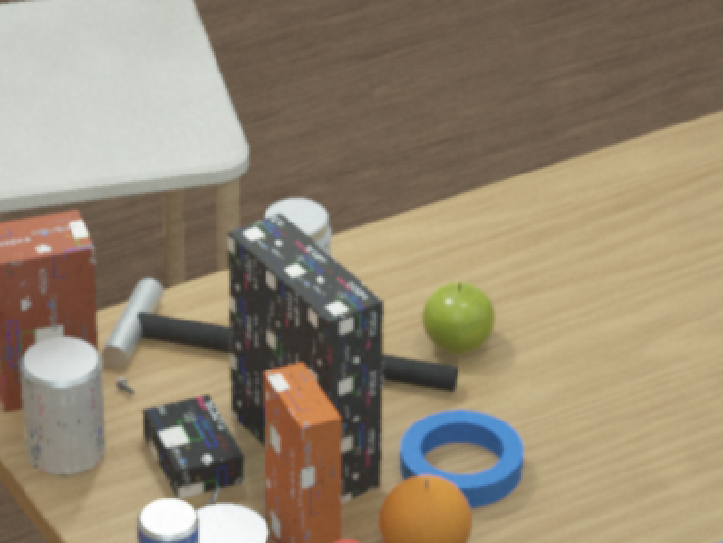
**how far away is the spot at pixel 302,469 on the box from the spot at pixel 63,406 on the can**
0.27 m

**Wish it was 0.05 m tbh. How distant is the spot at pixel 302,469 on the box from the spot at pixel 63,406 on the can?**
0.27 m

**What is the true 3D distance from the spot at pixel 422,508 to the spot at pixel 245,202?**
1.89 m

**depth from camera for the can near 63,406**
3.26 m

